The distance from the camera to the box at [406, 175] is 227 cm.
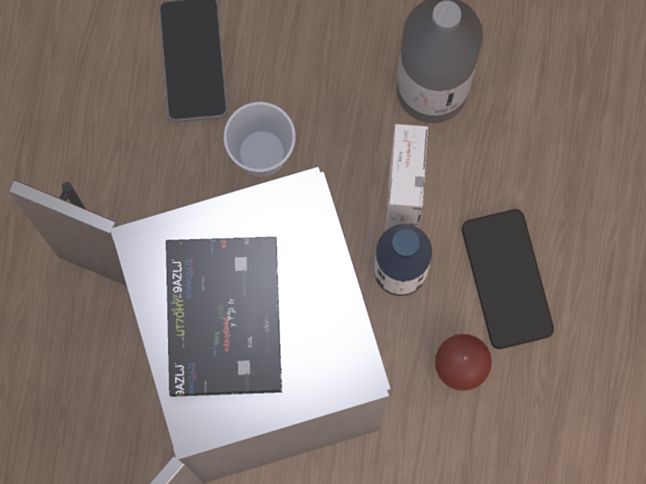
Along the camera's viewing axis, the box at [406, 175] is 227 cm out.
